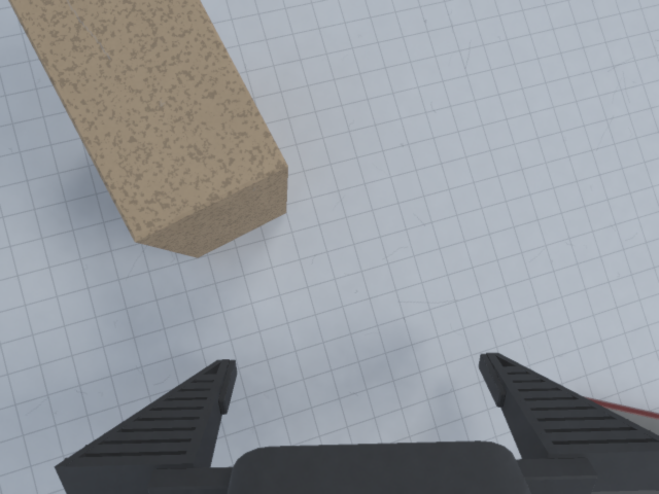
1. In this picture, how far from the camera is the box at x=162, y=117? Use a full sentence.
The distance from the camera to the box at x=162, y=117 is 102 mm.
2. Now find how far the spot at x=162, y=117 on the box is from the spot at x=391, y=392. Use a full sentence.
Measured point to point, the spot at x=162, y=117 on the box and the spot at x=391, y=392 are 136 mm apart.
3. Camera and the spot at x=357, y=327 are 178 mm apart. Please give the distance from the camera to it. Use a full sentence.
The camera is separated from the spot at x=357, y=327 by 178 mm.
